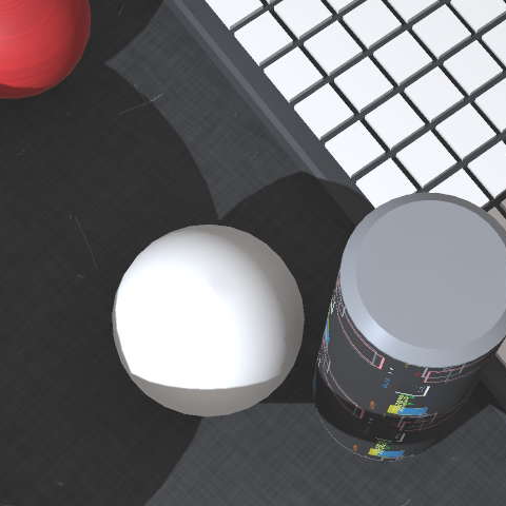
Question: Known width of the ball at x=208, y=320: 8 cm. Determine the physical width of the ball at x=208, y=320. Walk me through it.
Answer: True span = 8.0 cm, as given
Answer: 8.0 cm
